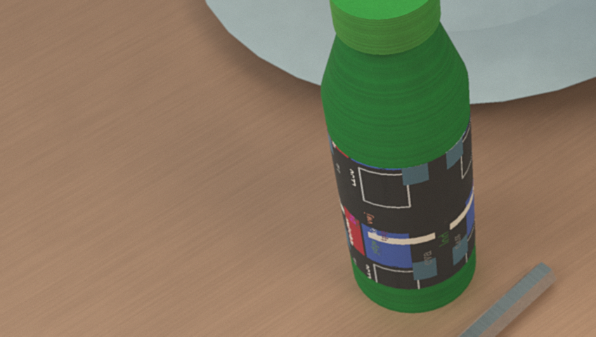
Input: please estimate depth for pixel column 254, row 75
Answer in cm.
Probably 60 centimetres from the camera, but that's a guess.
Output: 48.6
